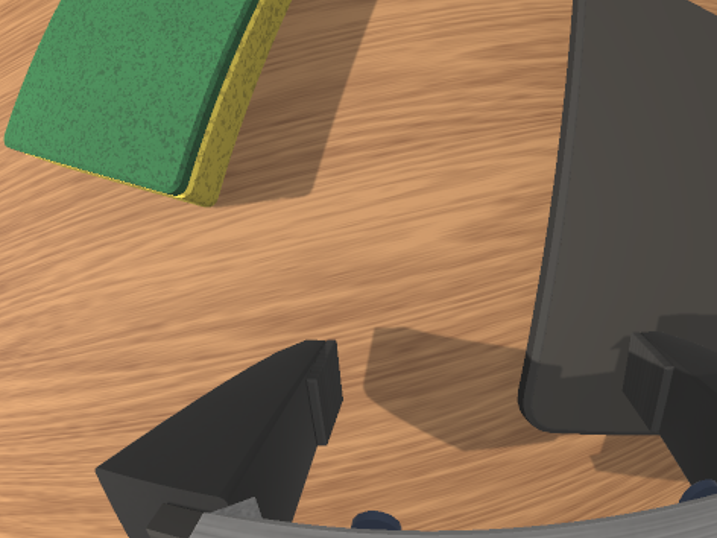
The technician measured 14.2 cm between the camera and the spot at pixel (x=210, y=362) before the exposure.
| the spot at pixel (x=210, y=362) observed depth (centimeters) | 14.2 |
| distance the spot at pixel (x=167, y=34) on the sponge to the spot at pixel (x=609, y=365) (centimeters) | 17 |
